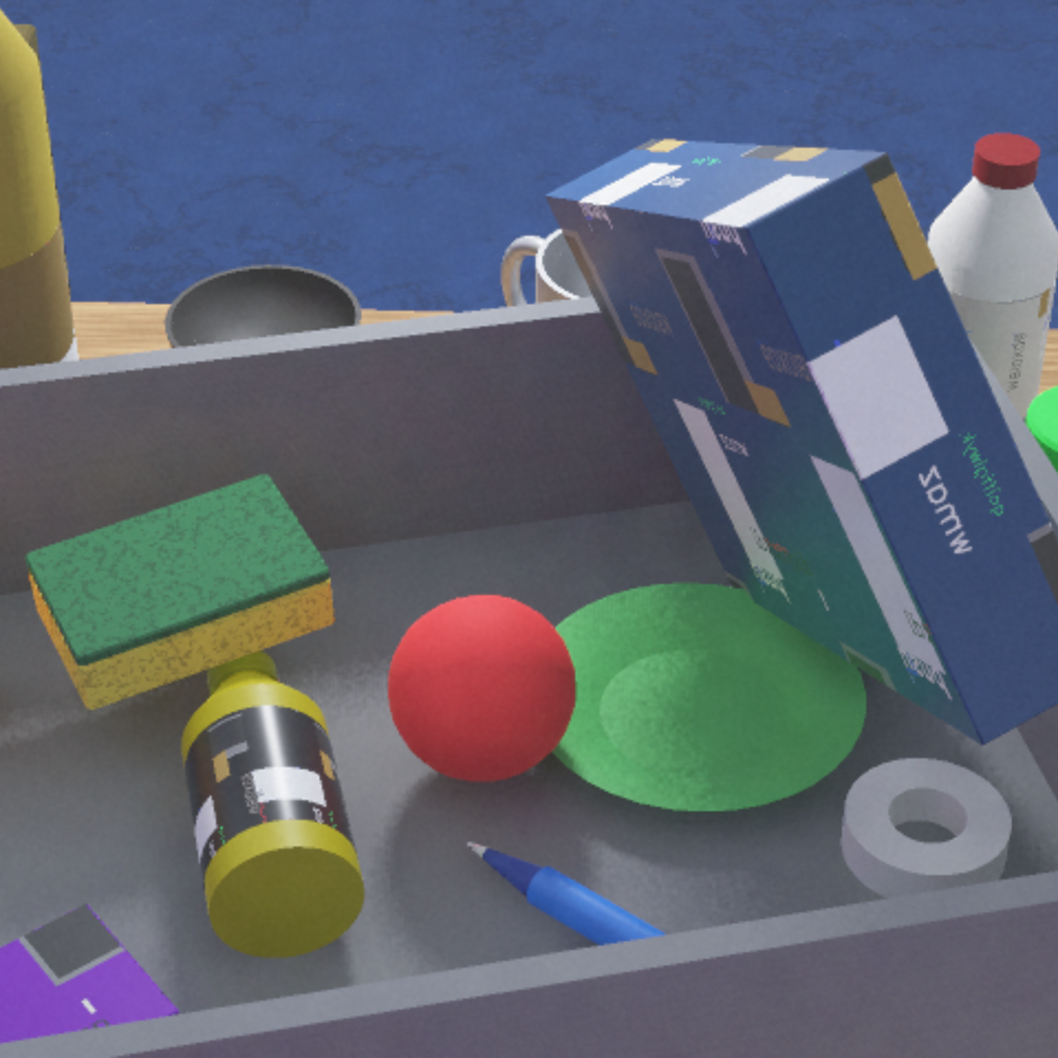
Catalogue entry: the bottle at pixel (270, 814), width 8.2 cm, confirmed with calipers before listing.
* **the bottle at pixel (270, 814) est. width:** 8.2 cm
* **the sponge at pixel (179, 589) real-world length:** 16 cm
